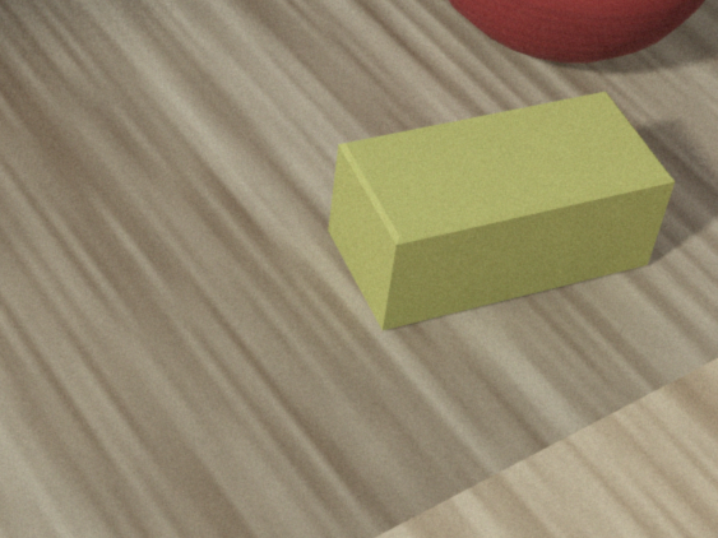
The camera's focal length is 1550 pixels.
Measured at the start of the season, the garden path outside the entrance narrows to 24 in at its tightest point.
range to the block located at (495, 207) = 10 in.
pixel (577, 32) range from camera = 12 in.
